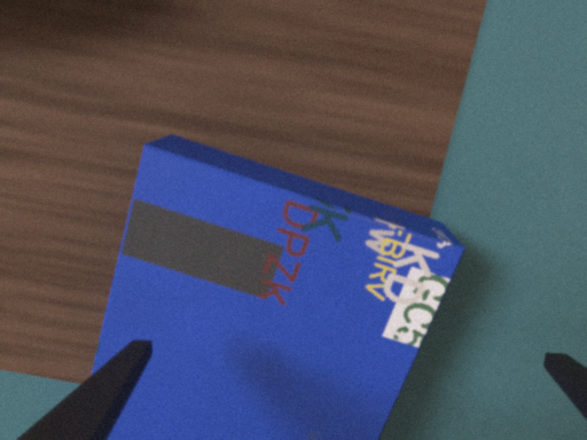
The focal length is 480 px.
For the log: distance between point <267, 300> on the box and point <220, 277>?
16 millimeters

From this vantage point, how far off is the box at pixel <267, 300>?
145 millimeters

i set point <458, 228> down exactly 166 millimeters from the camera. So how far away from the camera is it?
166 millimeters

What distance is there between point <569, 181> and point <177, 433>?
155 millimeters

